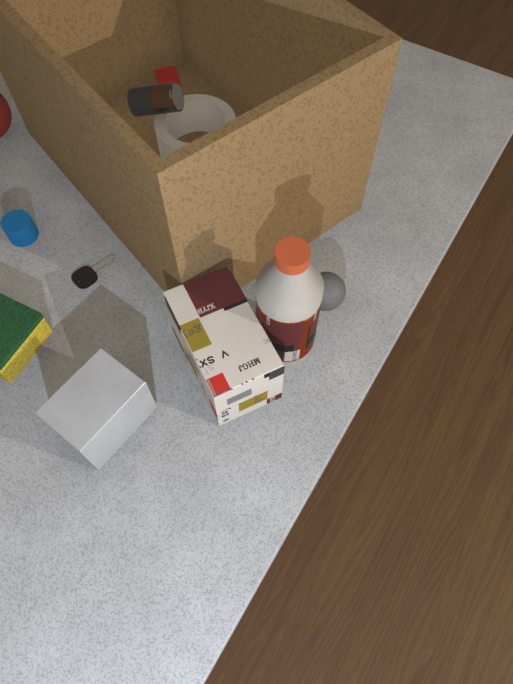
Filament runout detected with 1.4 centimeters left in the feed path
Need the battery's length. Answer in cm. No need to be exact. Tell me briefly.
I make the battery about 7 centimeters.
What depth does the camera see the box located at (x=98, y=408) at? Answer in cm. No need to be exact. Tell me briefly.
It's 48 centimeters away.
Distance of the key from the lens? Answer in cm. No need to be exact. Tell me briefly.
Depth: 62 centimeters.
